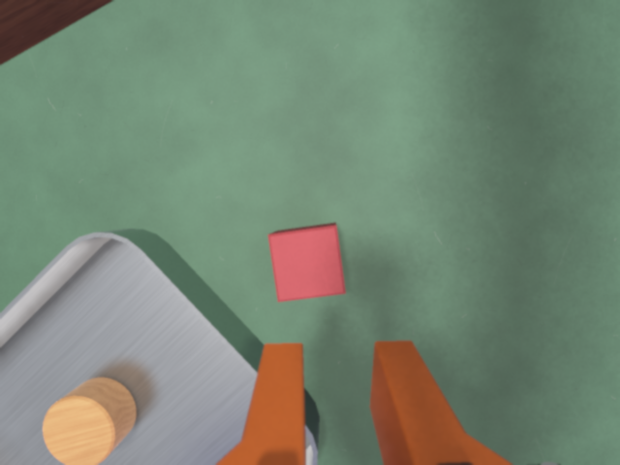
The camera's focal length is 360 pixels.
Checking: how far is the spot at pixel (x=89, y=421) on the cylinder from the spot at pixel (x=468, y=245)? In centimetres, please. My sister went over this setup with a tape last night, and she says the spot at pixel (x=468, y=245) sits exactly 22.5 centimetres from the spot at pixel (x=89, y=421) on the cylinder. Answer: 22.5 centimetres
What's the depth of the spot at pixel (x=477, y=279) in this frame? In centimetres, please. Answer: about 20.2 centimetres
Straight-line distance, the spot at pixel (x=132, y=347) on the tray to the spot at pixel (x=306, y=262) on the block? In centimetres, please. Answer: about 12.3 centimetres
